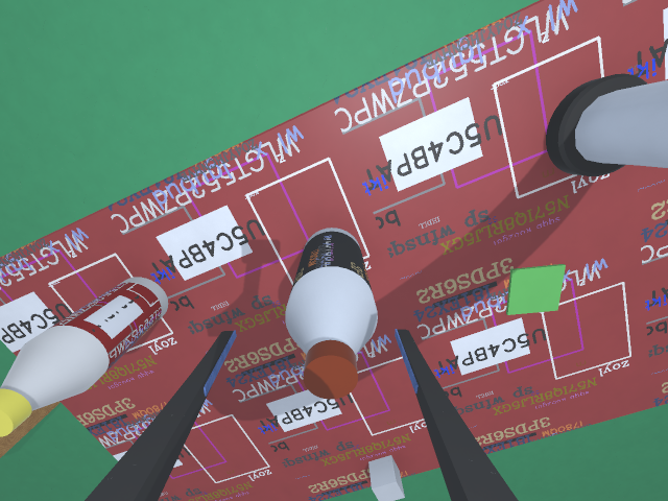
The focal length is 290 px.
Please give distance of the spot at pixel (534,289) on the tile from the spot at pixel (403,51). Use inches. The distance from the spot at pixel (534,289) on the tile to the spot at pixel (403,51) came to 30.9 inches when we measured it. 30.9
